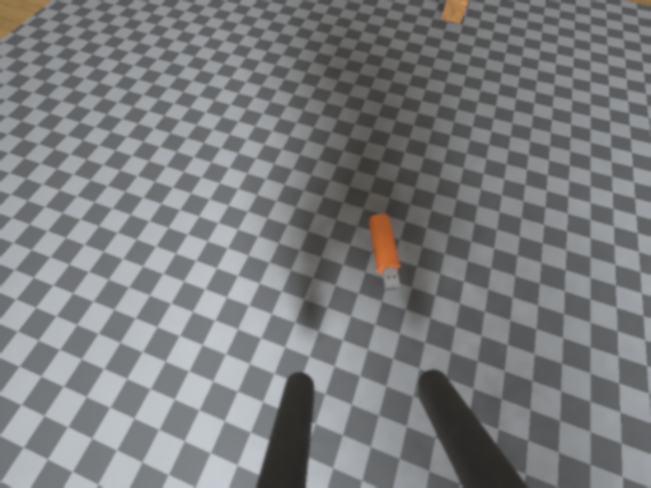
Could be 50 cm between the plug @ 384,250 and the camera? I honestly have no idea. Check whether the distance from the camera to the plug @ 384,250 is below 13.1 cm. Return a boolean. false
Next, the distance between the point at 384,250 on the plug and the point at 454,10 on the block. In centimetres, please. I get 26.6 cm.
